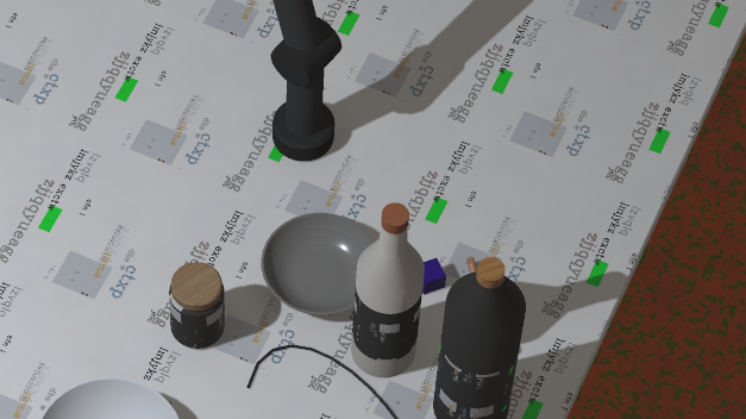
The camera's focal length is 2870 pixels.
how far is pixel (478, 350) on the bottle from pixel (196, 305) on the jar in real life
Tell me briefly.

About 0.35 m, straight-line.

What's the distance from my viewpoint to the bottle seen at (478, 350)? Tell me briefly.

Looks like 3.13 m.

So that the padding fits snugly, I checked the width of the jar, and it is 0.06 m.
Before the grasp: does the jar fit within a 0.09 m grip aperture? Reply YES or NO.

YES

